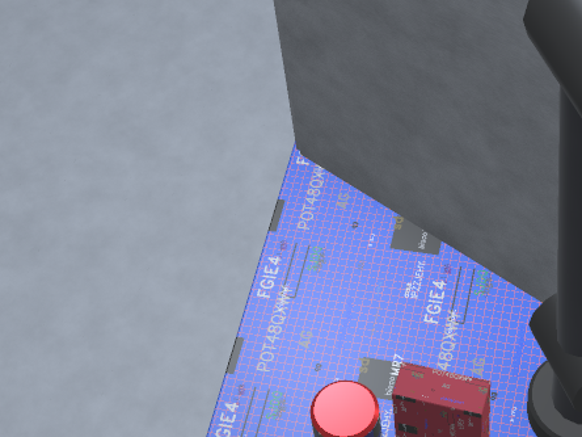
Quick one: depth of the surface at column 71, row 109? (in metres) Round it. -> 2.8
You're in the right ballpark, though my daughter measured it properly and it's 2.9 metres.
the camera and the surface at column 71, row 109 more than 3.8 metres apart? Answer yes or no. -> no
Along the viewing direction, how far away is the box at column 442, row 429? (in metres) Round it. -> 1.4
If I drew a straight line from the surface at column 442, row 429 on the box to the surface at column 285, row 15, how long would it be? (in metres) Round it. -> 0.5
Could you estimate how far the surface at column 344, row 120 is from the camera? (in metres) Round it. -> 1.6
